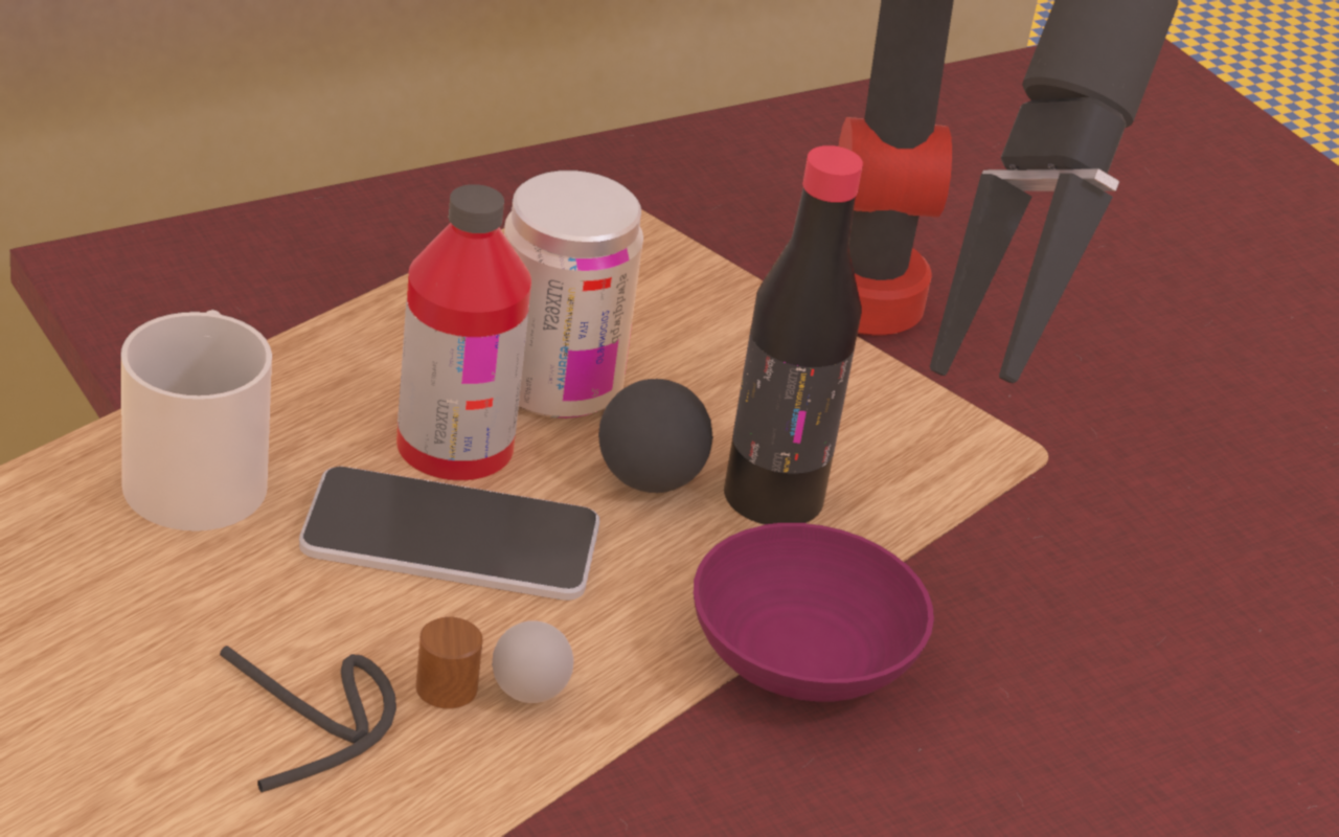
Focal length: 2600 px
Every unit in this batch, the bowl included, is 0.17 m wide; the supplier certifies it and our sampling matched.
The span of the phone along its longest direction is 0.21 m.
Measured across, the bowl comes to 0.17 m.
